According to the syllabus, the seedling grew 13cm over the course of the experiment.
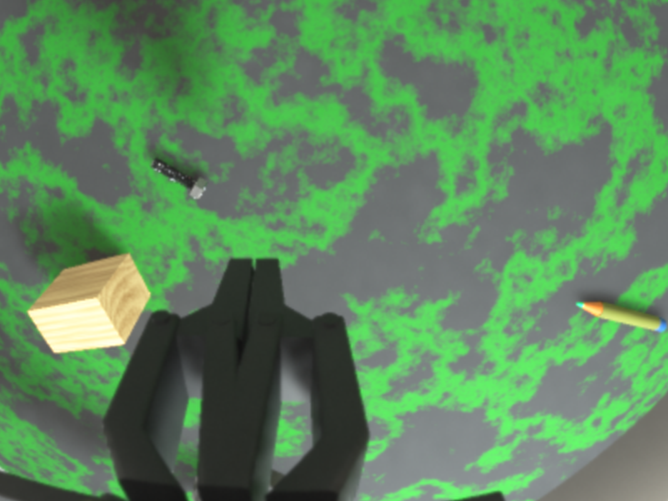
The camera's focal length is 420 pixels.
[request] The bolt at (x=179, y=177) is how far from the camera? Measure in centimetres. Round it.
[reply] I'd say 18cm.
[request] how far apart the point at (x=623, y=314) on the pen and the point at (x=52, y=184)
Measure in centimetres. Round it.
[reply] About 36cm.
